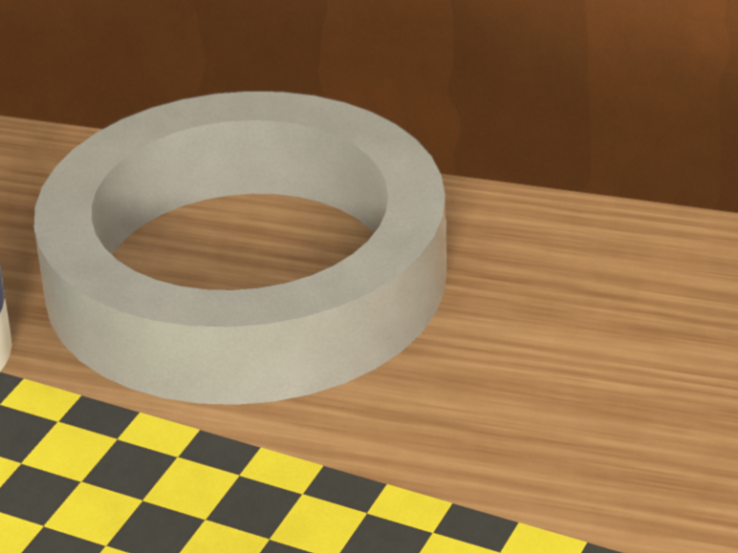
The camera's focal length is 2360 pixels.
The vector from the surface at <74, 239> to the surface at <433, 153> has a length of 14 inches.
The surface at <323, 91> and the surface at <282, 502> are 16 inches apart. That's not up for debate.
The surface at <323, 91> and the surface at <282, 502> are 16 inches apart.
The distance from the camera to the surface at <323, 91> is 36 inches.
